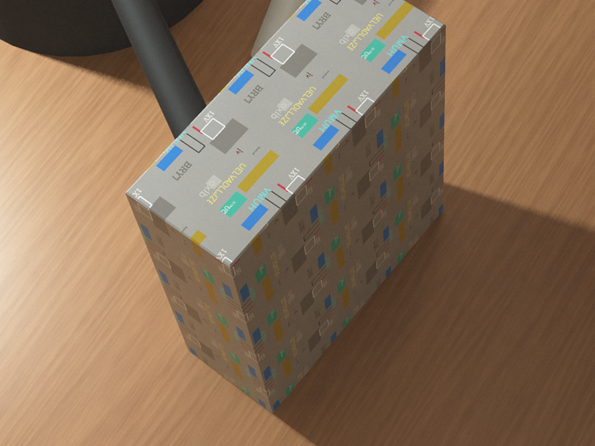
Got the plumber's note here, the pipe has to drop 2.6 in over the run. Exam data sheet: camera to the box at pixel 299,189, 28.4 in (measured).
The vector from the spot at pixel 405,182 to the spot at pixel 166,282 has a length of 6.1 in.
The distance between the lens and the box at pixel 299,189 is 28.4 in.
